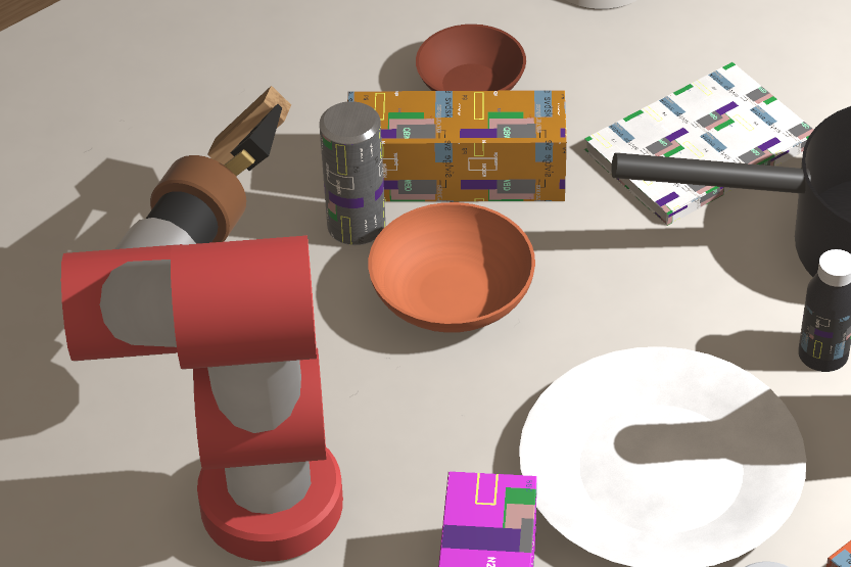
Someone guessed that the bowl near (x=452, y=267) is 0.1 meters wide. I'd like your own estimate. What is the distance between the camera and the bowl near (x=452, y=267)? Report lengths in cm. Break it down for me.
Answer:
True size ~ 14.4 cm
Edges: (369, 267), (533, 267)
Size in the image = 533 - 369 = 164 px
Focal length ~ 2310 px
Depth = focal length * true size / size in the image = 2310 * 14.4 / 164 = 202.8 cm
